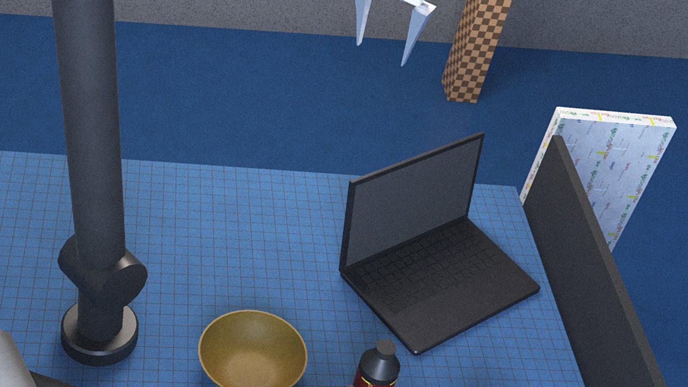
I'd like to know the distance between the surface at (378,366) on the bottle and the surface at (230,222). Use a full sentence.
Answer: The segment joining the surface at (378,366) on the bottle and the surface at (230,222) has a length of 0.5 metres.
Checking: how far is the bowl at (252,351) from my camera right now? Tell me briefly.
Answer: The depth of the bowl at (252,351) is 1.6 metres.
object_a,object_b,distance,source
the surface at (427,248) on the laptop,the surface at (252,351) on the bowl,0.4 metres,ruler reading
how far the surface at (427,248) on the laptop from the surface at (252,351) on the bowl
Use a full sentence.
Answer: From the surface at (427,248) on the laptop to the surface at (252,351) on the bowl it is 0.4 metres.
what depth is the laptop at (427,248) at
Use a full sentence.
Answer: The camera is separated from the laptop at (427,248) by 1.8 metres.
